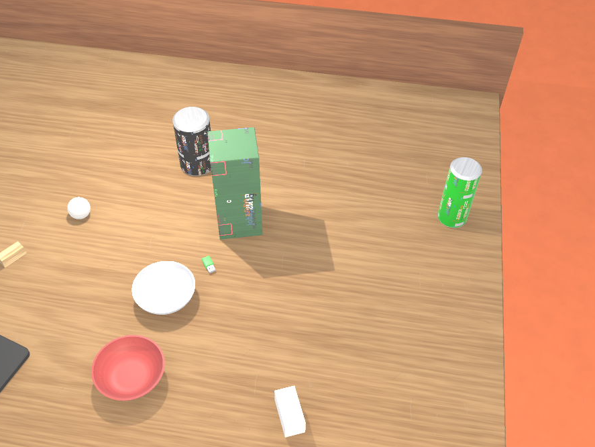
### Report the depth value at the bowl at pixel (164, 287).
The bowl at pixel (164, 287) has a depth from the camera of 117.7 cm.

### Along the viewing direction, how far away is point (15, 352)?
The camera sees point (15, 352) at a depth of 108.7 cm.

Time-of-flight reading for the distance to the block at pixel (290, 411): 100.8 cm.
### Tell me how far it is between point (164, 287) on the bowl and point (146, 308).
A string stretched from point (164, 287) on the bowl to point (146, 308) would measure 5.4 cm.

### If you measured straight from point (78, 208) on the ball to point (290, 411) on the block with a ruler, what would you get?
Between point (78, 208) on the ball and point (290, 411) on the block, the distance is 53.6 cm.

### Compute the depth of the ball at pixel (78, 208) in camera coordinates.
The depth at the ball at pixel (78, 208) is 124.4 cm.

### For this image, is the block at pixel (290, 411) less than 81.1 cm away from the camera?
no

